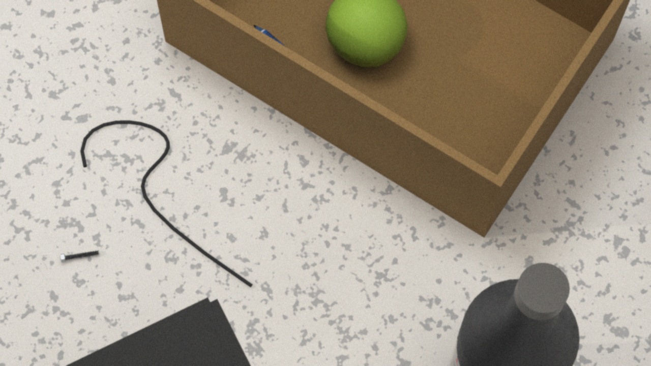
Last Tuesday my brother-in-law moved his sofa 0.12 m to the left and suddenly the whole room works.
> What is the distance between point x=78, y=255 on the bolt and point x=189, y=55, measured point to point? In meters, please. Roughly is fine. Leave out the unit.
0.19
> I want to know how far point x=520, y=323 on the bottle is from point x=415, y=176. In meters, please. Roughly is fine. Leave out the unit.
0.29
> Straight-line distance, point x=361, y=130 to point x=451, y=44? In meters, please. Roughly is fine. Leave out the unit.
0.14
